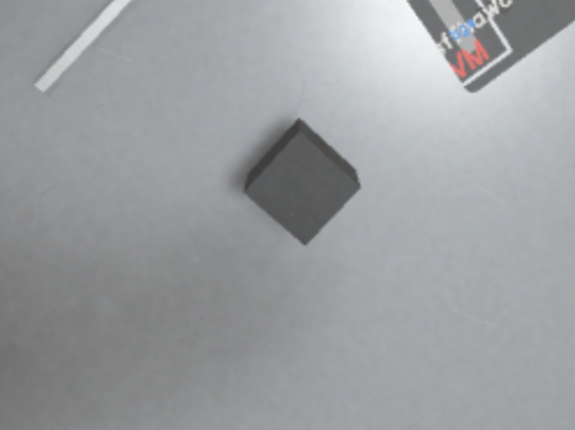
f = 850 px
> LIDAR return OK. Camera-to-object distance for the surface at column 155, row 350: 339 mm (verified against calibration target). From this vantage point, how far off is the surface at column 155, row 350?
339 mm
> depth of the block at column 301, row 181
approximately 290 mm
